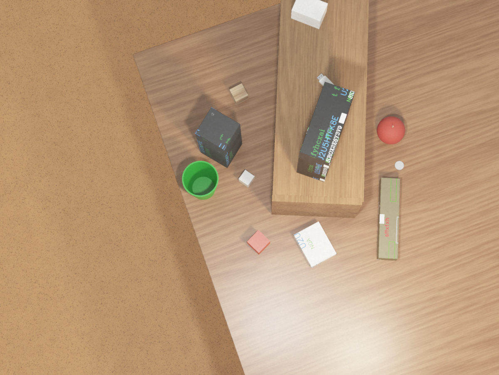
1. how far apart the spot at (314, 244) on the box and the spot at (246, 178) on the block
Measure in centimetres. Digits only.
22
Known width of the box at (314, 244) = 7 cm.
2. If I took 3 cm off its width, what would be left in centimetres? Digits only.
4
